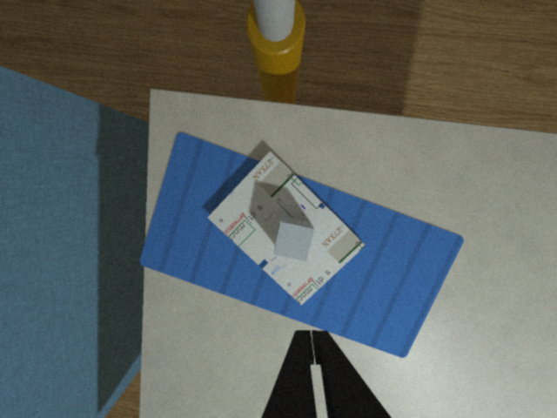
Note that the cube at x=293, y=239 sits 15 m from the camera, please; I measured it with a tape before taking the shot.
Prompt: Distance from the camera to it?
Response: I think there's been a mix-up: it looks like 0.365 m, not 15 m.

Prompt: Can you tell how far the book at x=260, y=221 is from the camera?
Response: About 0.415 m from the camera.

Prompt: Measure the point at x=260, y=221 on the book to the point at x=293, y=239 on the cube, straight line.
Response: I get 0.077 m.

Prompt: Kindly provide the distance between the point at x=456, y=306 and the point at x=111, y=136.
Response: Roughly 0.915 m in a straight line.

